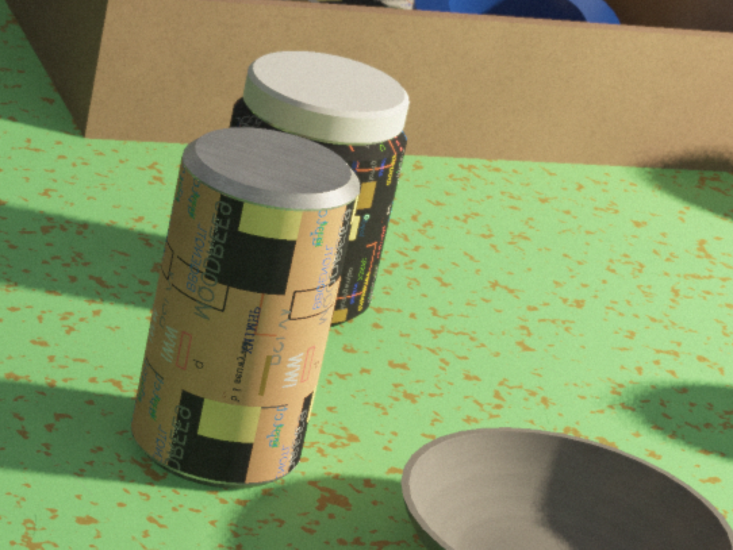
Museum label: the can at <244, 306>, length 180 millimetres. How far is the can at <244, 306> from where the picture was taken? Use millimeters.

1229 millimetres

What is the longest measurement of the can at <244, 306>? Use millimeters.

180 millimetres

